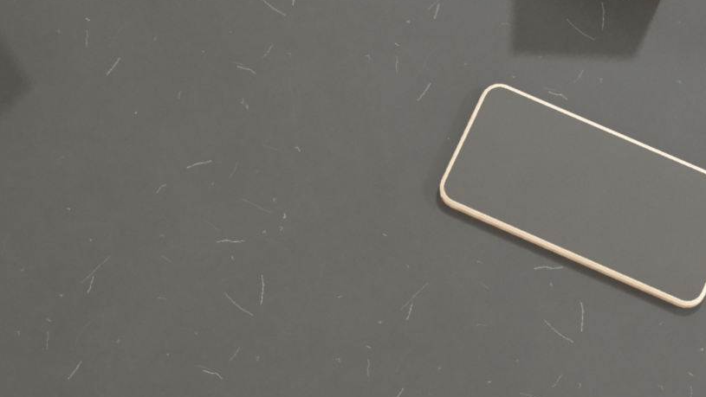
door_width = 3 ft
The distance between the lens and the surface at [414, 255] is 4 ft.
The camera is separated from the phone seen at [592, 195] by 4 ft.
